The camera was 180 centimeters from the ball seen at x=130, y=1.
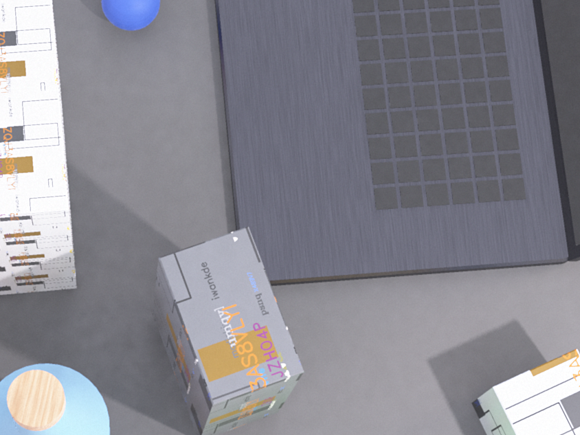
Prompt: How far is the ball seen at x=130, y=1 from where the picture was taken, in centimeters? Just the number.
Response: 180

